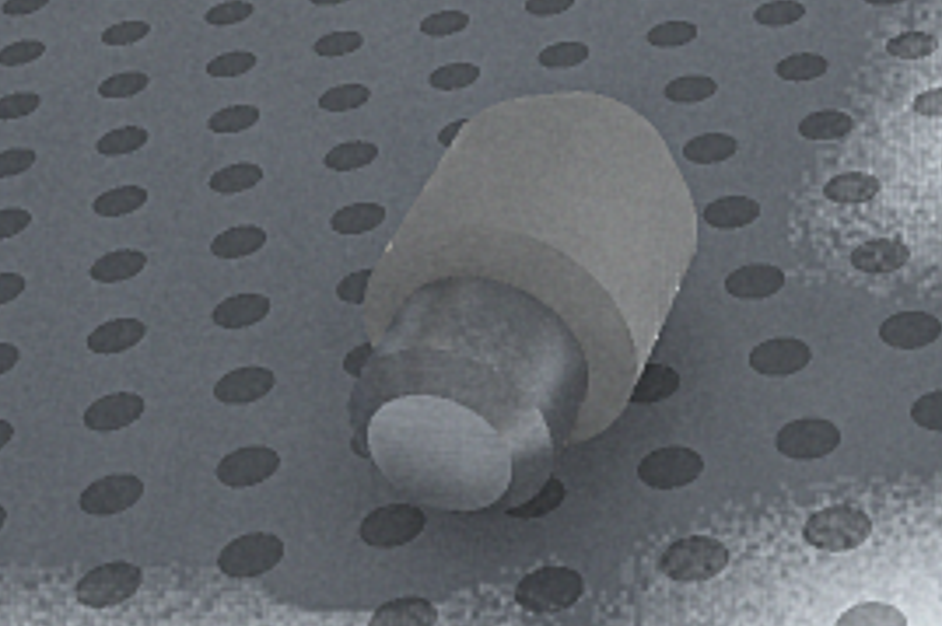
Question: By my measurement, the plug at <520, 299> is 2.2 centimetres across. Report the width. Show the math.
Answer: True span ≈ 2.2 cm (as stated)
Answer: 2.2 cm
